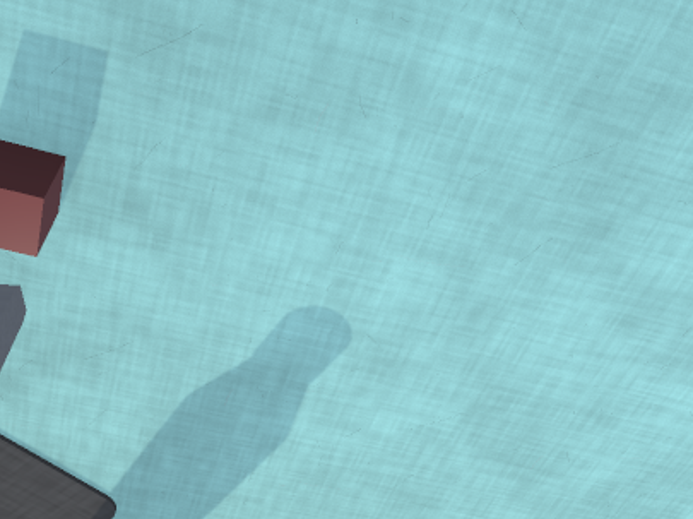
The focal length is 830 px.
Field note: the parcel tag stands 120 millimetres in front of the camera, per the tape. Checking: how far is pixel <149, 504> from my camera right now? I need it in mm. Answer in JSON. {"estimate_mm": 488}
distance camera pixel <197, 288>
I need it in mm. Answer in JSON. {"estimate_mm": 382}
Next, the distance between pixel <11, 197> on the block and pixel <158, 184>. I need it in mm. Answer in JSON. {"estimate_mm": 59}
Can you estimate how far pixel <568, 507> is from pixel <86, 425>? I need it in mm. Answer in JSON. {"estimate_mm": 273}
